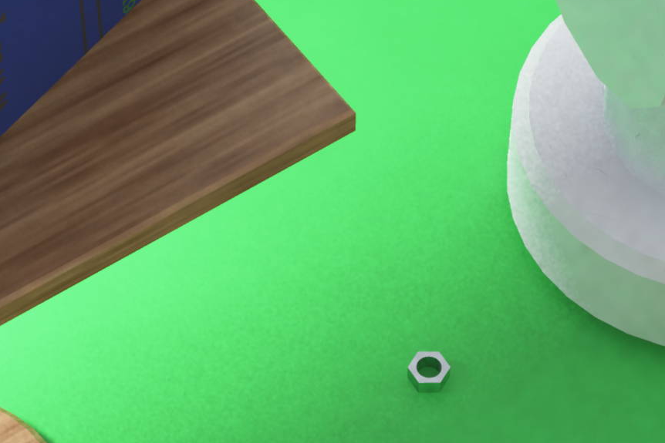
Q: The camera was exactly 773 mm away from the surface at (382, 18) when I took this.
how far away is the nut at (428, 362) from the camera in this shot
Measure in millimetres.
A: 705
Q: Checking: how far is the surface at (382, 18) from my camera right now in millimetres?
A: 773
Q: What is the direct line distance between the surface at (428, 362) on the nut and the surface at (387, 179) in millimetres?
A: 59
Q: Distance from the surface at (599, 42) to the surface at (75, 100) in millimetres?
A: 149
